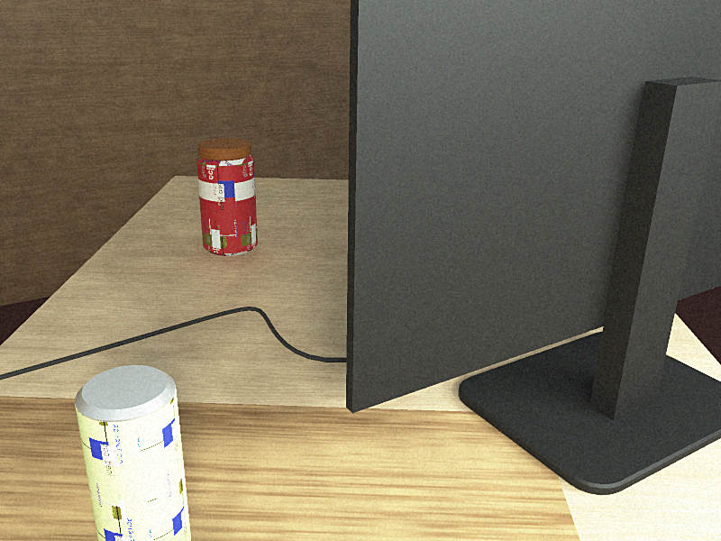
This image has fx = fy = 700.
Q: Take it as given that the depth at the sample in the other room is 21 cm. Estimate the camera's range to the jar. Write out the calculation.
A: Actual span ≈ 15.2 cm
Edge pixels: (223, 138), (231, 255)
Apparent span = √((231 − 223)² + (255 − 138)²) = 117 px
Depth = focal length × actual span / apparent span = 700 × 15.2 / 117 = 90.9 cm
